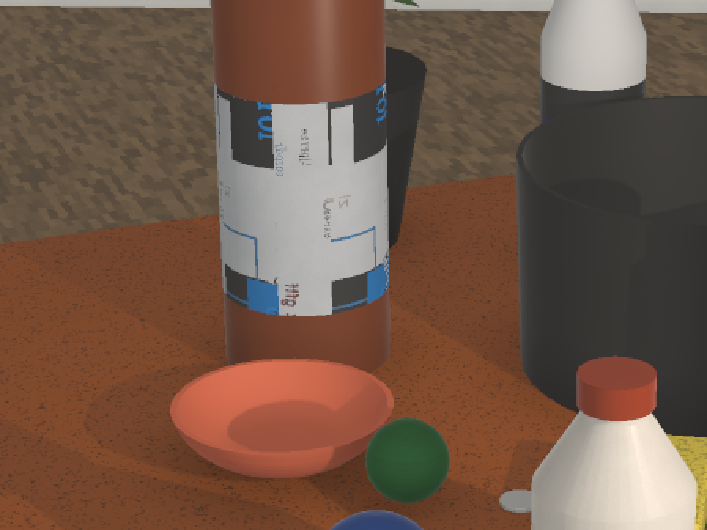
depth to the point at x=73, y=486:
1151 millimetres
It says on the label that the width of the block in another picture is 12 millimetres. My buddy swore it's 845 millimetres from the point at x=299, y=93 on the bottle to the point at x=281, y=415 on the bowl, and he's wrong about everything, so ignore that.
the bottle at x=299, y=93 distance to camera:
1187 millimetres
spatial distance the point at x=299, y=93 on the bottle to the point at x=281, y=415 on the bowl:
162 millimetres
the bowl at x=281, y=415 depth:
1204 millimetres
